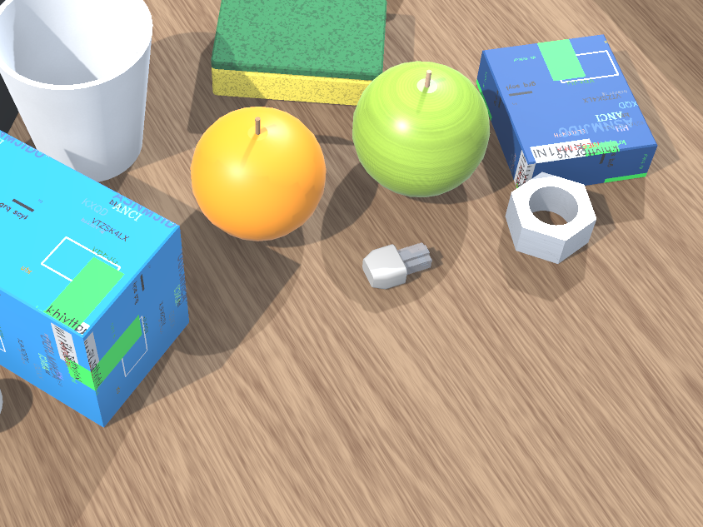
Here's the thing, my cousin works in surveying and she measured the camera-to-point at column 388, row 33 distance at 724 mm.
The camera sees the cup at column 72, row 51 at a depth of 648 mm.
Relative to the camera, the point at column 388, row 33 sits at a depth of 724 mm.
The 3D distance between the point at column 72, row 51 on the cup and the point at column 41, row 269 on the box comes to 174 mm.
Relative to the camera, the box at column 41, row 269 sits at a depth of 520 mm.
